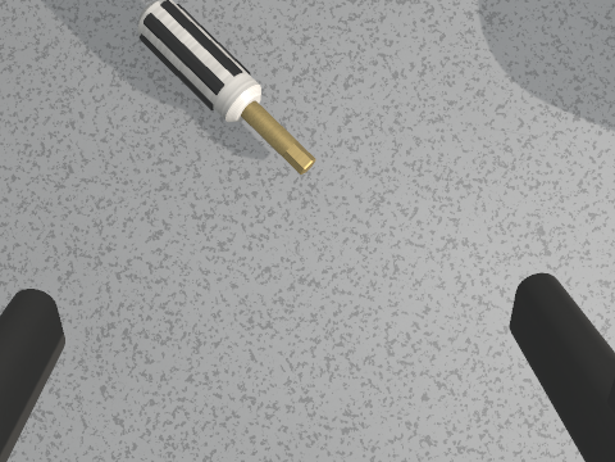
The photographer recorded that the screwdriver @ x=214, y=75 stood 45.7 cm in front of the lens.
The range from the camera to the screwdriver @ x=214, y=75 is 45.7 cm.
